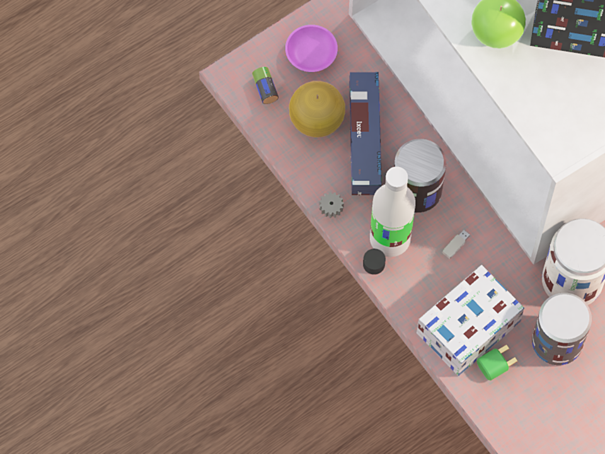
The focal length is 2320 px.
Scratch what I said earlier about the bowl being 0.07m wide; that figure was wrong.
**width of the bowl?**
0.08m

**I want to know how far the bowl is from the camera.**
3.51m

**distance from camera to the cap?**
3.37m

